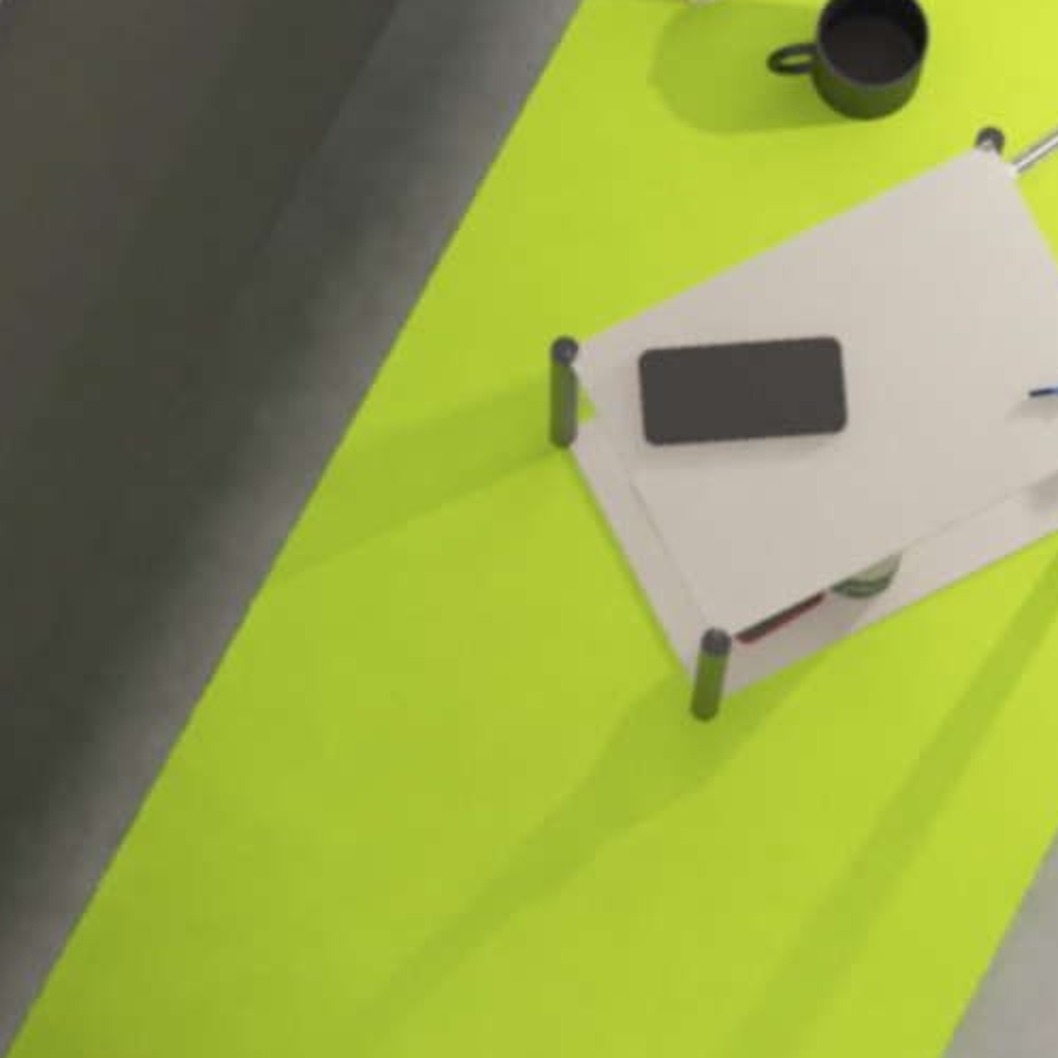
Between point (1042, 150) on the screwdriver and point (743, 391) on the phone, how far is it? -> 0.45 m.
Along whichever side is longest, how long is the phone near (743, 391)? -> 0.14 m.
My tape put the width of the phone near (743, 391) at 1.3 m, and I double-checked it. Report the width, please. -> I think there's been a mix-up: it looks like 0.07 m, not 1.3 m.
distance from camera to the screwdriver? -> 4.4 m.
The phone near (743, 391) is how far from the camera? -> 4.06 m.
